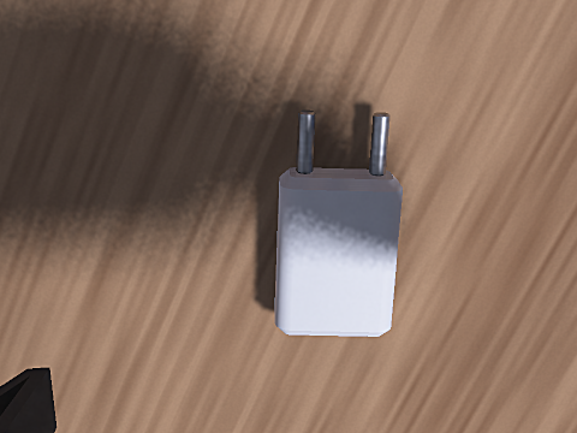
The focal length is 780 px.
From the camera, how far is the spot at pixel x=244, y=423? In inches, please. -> 9.3
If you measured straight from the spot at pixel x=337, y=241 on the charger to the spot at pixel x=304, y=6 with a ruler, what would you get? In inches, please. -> 2.4
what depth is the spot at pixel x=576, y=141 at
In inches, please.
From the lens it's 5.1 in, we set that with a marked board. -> 5.1
